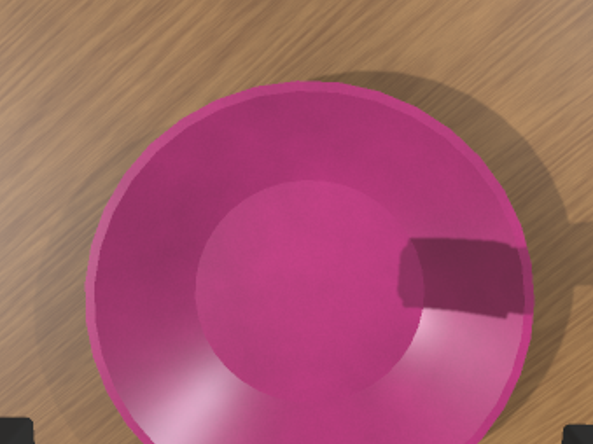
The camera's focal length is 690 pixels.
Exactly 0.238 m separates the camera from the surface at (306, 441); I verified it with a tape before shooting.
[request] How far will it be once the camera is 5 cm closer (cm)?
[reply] 18.8 cm
